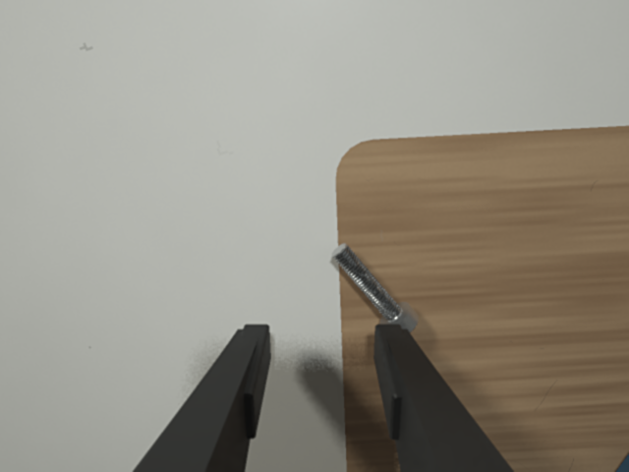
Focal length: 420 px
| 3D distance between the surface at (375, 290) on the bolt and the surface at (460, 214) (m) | 0.03 |
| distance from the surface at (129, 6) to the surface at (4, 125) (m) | 0.05 |
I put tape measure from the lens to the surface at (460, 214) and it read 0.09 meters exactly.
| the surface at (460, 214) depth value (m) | 0.09 |
